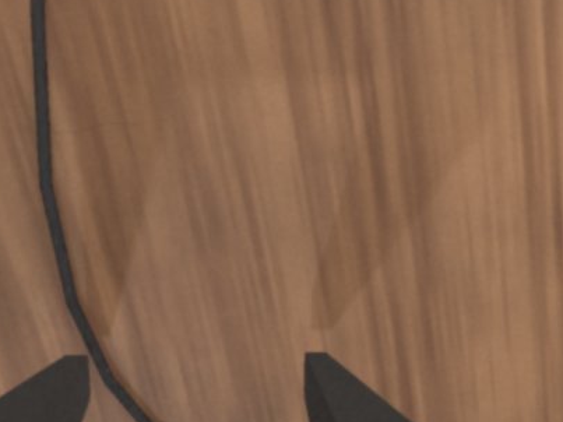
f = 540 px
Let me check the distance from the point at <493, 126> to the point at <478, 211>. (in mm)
26 mm.
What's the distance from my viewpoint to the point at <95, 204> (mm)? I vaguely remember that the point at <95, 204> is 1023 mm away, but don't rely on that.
157 mm.
